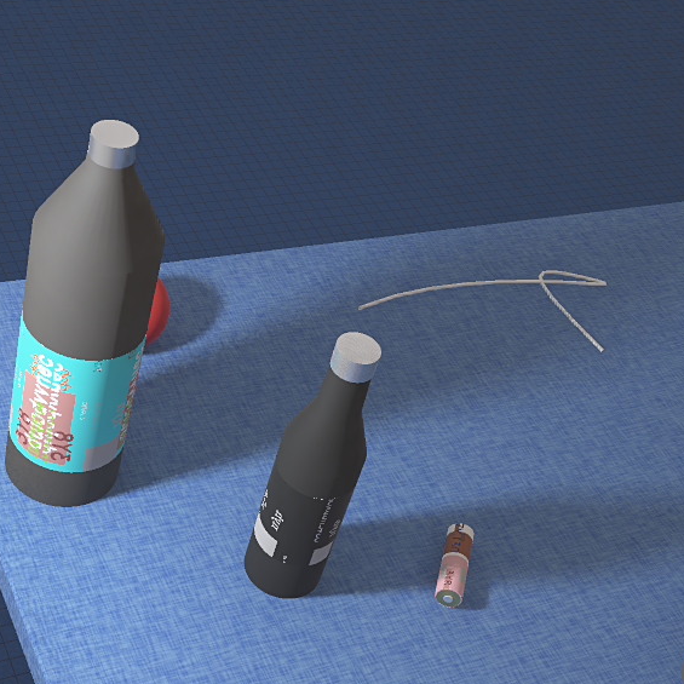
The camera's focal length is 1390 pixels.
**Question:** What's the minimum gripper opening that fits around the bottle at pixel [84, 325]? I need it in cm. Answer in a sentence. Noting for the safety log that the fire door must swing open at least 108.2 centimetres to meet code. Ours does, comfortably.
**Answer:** In reality, the bottle at pixel [84, 325] is 8.4 centimetres wide.

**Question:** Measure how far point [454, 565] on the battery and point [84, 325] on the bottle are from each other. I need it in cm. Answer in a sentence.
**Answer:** Between point [454, 565] on the battery and point [84, 325] on the bottle, the distance is 35 centimetres.

